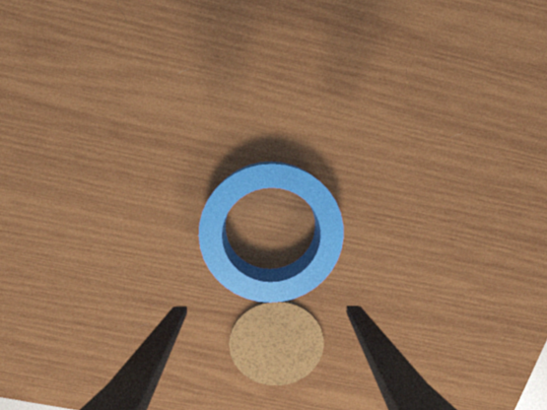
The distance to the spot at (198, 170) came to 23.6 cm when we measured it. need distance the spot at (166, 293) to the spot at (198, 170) around 11.4 cm
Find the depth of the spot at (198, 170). 23.6 cm
